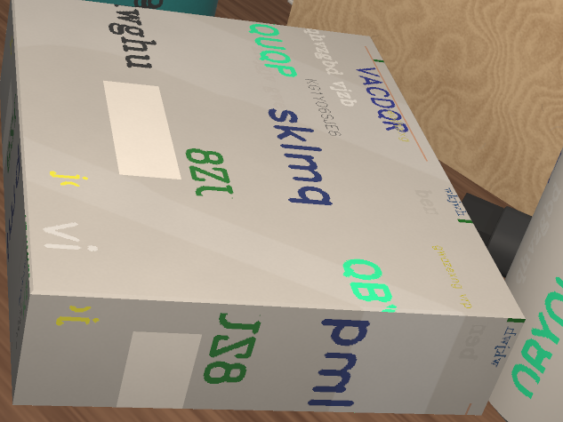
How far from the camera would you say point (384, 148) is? 404 mm
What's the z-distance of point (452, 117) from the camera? 479 mm
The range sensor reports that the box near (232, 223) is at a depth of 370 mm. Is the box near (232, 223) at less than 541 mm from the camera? yes
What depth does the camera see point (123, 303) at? 330 mm
